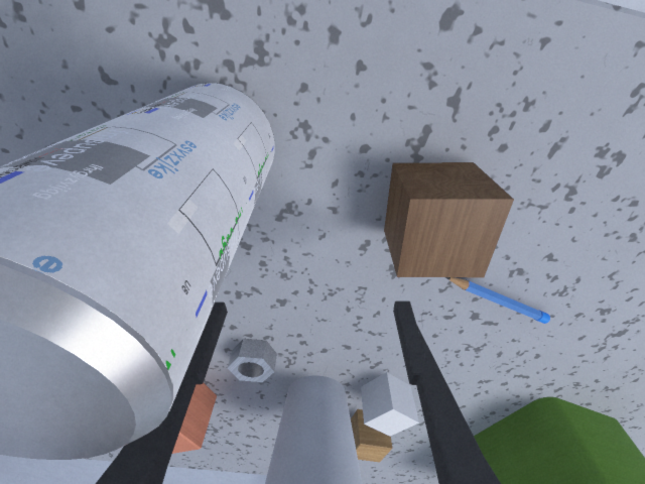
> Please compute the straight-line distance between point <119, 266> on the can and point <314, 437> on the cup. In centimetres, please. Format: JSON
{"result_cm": 23}
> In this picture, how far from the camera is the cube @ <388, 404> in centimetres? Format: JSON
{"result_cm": 24.9}
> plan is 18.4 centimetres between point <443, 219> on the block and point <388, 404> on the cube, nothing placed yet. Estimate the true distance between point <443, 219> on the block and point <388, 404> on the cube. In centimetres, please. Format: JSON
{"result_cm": 18.3}
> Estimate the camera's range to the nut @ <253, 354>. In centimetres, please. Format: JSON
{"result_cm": 23.6}
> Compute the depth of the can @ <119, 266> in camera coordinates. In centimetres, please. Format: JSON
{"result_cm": 4.7}
